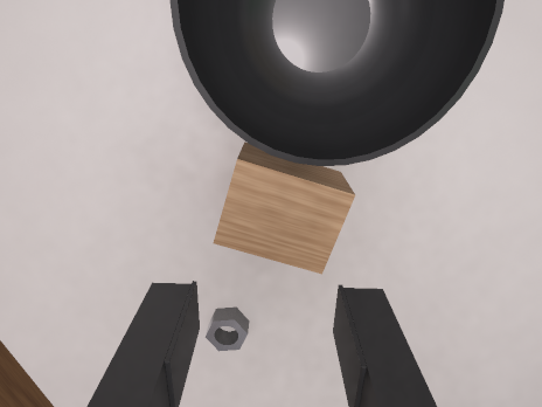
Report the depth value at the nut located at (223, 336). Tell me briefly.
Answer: Roughly 25cm from the viewpoint.
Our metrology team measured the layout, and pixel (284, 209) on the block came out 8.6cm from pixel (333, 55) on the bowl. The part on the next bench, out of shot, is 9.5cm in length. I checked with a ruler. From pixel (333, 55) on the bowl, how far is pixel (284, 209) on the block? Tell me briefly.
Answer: Straight line: 8.6cm.
